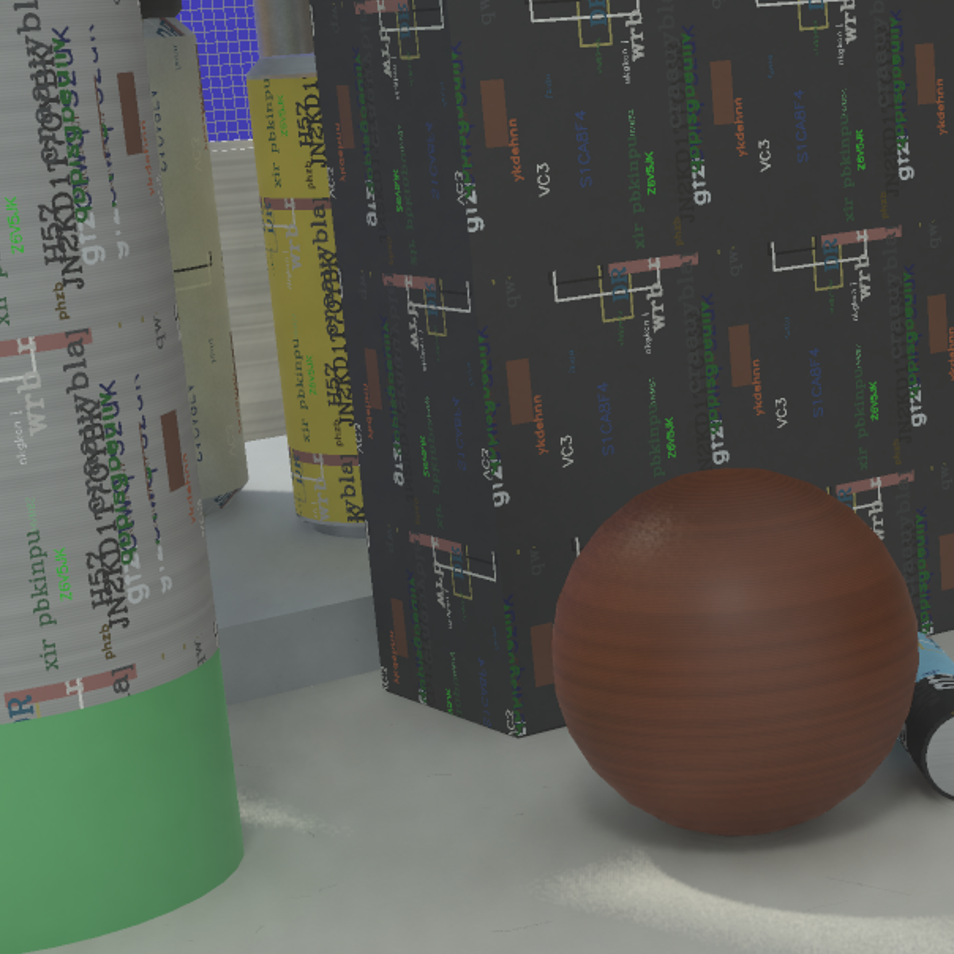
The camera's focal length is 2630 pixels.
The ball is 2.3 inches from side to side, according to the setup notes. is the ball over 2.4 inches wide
Nope
